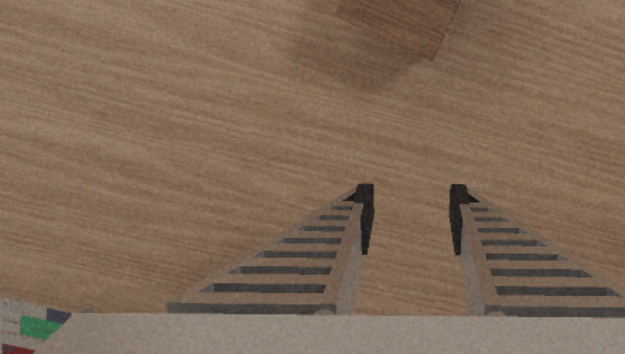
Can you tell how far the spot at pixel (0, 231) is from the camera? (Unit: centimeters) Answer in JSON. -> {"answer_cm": 29.8}
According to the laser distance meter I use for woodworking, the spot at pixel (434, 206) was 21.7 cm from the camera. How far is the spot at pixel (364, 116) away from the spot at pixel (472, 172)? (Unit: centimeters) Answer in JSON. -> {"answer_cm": 6.2}
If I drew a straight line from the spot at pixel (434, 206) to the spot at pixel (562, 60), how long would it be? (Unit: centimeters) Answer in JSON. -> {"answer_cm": 9.6}
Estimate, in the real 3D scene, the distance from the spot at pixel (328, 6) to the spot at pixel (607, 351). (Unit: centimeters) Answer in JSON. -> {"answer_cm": 17.5}
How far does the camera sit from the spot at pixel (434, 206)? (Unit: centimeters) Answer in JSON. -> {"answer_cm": 21.7}
